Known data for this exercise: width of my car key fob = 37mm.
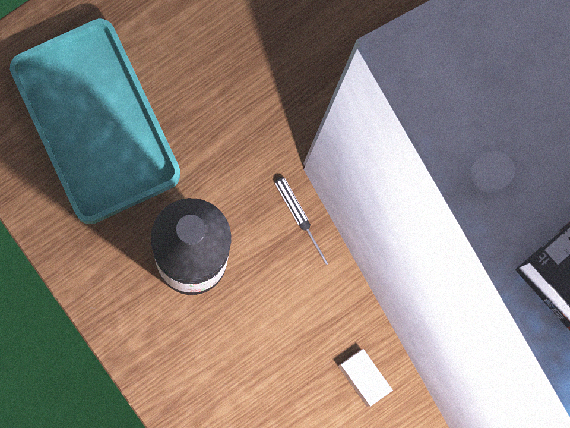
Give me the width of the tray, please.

141mm

